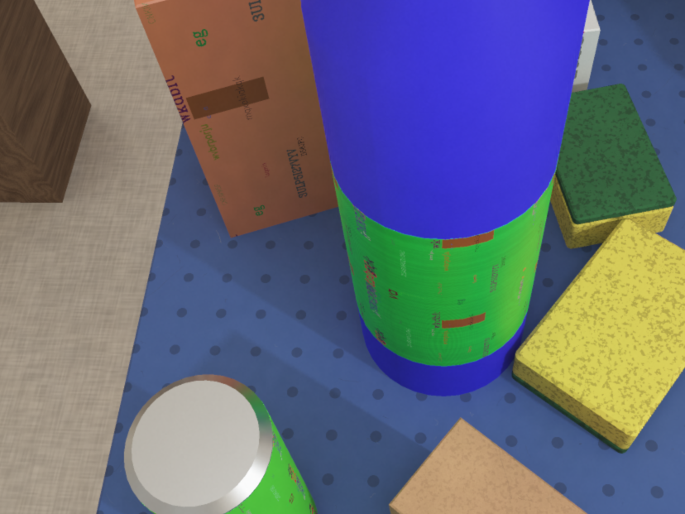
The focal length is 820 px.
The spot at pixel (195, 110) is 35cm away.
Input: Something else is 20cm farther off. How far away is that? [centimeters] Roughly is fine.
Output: 55cm
